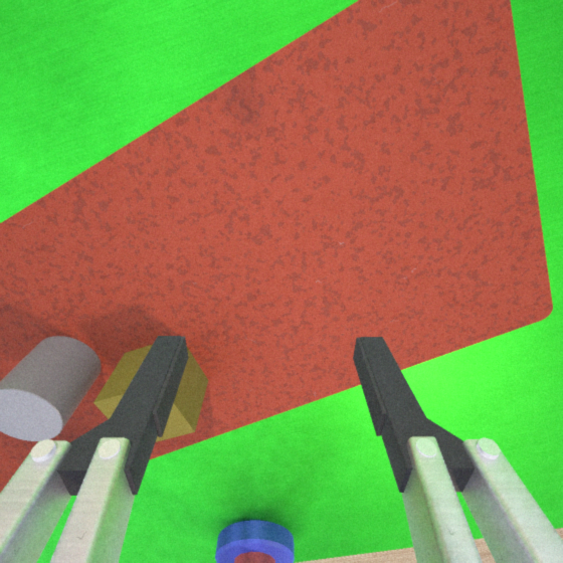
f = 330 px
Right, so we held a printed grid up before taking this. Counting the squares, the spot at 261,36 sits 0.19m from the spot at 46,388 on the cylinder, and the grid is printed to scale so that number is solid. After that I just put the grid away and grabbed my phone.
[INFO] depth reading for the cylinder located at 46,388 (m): 0.165
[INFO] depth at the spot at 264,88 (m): 0.135
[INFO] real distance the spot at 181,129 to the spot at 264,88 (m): 0.04
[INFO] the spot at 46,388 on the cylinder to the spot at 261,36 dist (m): 0.19
